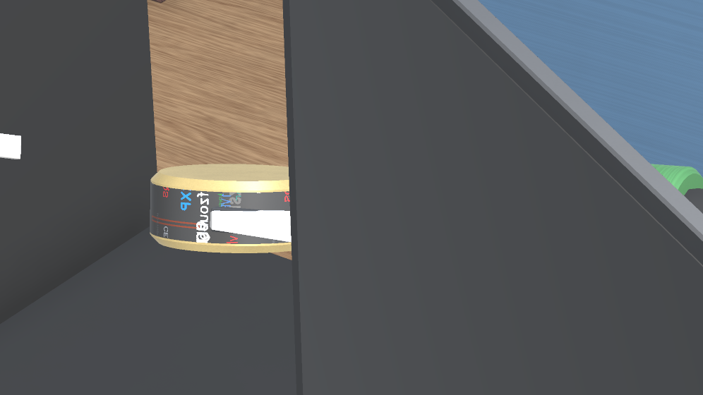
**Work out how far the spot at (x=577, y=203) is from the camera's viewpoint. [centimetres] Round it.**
105 centimeters

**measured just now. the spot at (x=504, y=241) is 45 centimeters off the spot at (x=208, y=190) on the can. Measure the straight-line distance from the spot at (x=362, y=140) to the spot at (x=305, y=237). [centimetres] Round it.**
10 centimeters

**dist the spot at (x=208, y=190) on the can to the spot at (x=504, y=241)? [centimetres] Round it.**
45 centimeters

